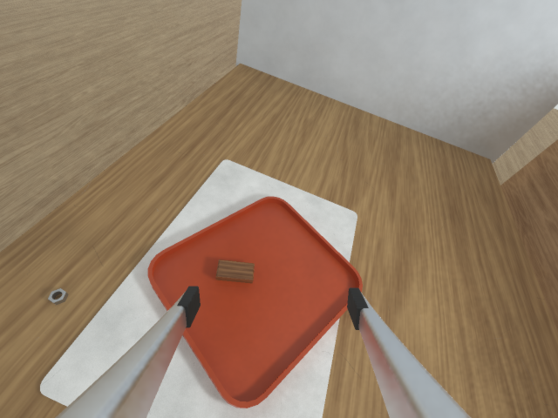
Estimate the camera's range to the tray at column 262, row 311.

297 mm

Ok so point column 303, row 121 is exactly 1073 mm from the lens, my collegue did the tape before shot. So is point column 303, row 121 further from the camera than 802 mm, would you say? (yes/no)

yes

